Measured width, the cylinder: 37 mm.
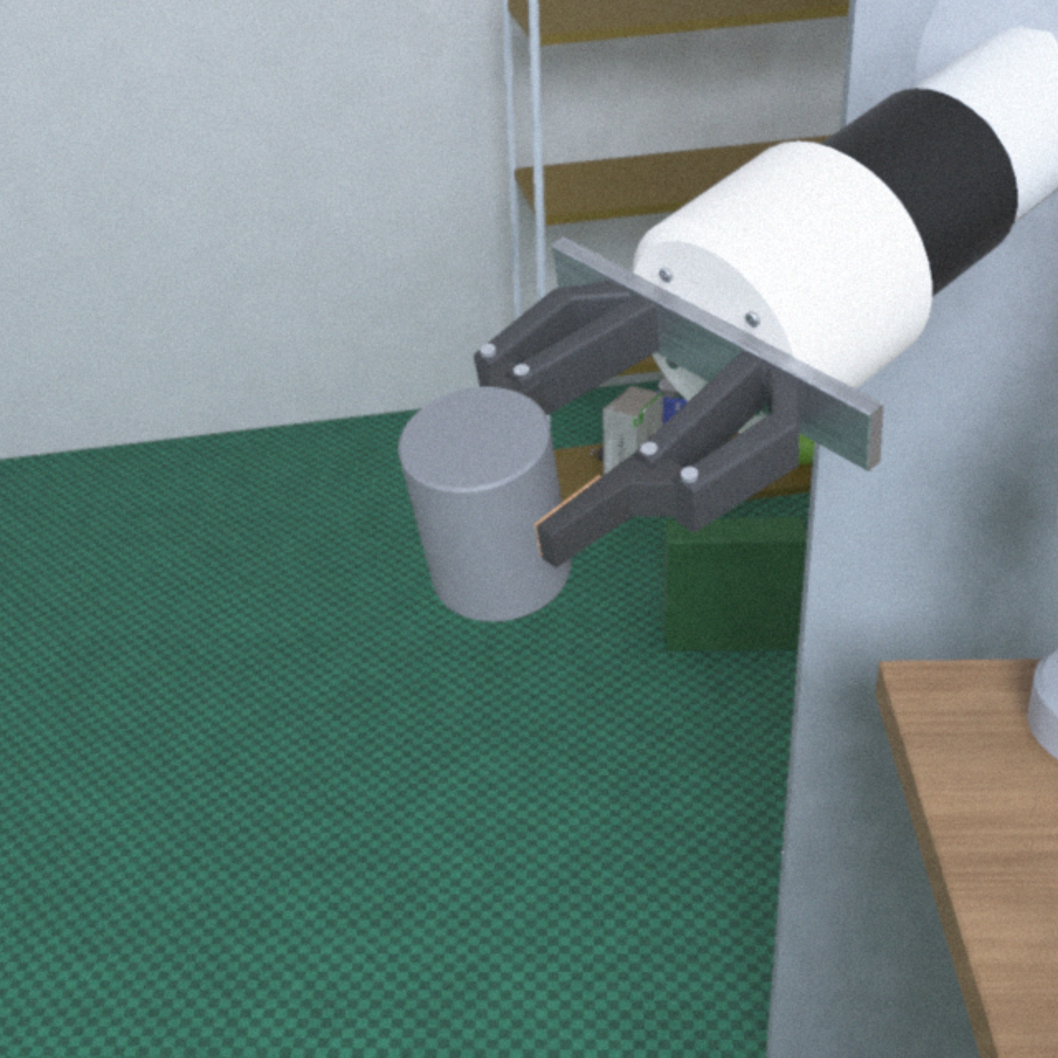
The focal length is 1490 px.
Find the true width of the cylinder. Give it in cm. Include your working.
Actual size = 3.7 cm, as given
Answer: 3.7 cm
